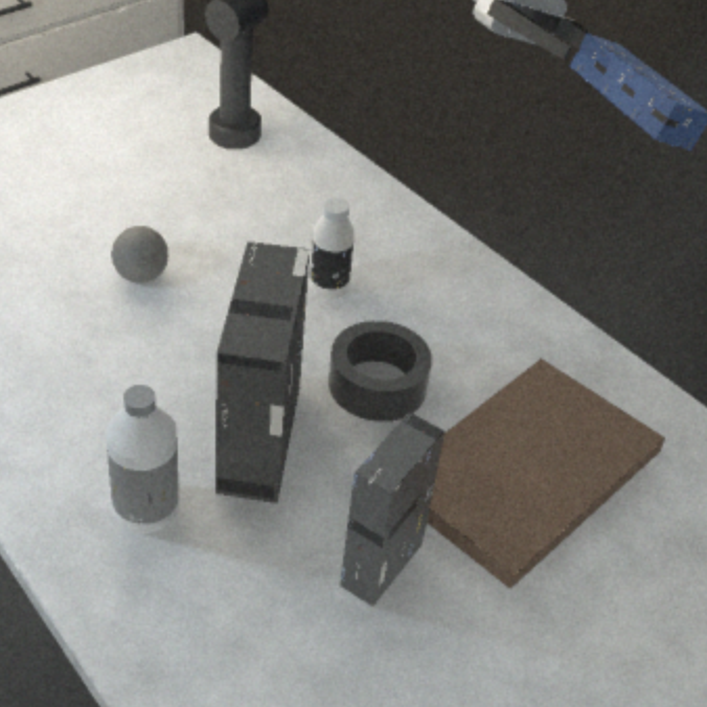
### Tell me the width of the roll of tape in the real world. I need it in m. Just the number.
0.105

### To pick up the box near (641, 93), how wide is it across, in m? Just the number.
0.048

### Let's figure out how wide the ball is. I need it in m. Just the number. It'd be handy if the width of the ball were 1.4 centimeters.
0.063

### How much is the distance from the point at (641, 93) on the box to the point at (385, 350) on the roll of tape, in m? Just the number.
0.389

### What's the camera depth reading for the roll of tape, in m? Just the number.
1.319

